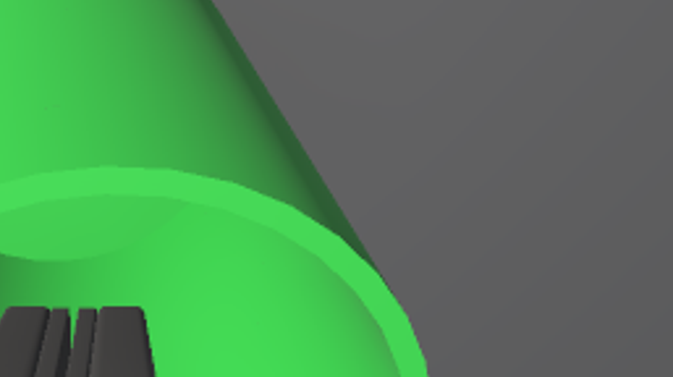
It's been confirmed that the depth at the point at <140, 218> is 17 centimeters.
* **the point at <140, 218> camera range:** 17 centimeters
